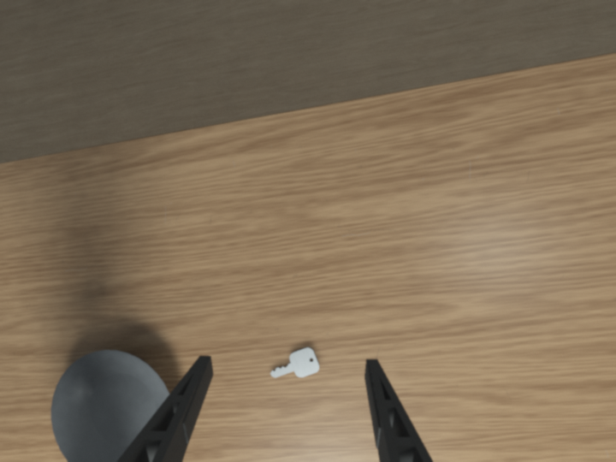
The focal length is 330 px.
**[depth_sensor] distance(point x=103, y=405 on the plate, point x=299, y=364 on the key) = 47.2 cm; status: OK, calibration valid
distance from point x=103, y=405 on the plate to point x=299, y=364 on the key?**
47.2 cm

